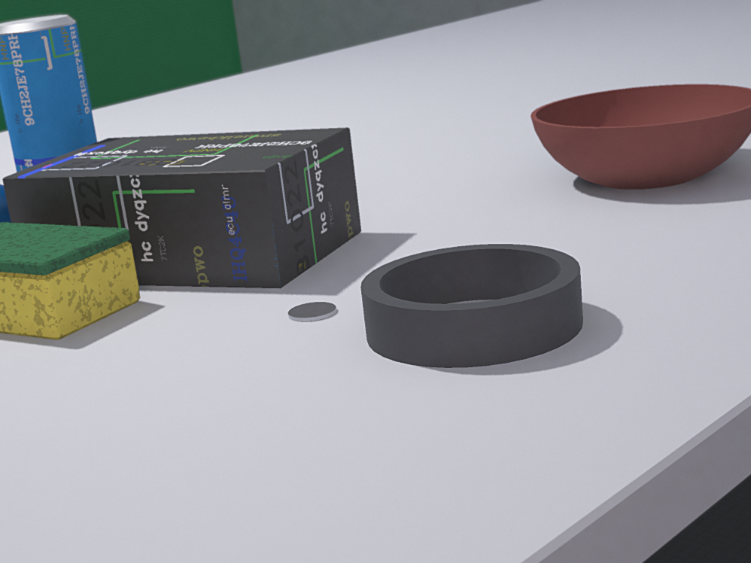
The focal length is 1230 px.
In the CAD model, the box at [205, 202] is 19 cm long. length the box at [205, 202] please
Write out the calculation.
Real span ≈ 19.0 cm (given)
So the length is 19.0 cm.
